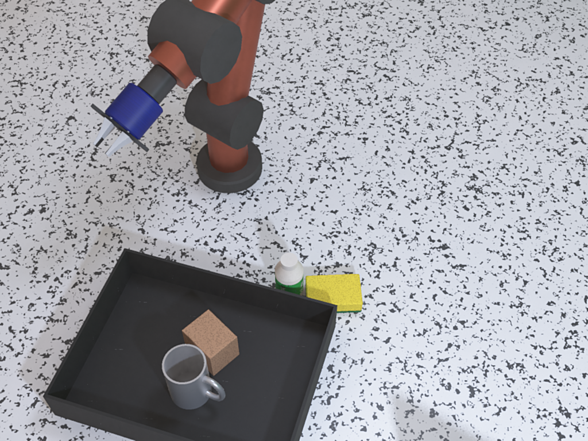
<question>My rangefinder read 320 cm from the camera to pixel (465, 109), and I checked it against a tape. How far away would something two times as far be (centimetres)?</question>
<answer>640 cm</answer>
